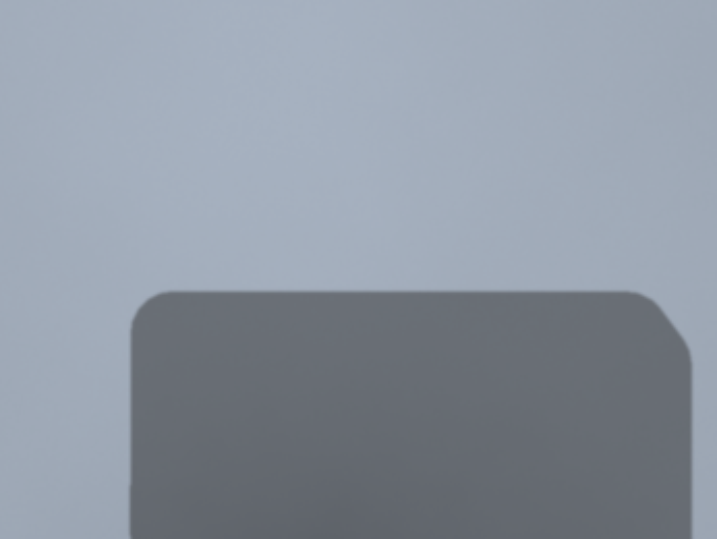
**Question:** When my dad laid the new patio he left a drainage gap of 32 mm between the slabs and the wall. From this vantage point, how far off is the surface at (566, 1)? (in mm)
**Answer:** 127 mm

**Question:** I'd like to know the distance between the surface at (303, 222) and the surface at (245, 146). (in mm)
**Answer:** 14 mm

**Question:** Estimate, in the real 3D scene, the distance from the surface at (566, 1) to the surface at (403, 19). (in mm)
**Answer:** 24 mm

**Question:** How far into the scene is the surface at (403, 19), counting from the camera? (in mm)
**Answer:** 126 mm

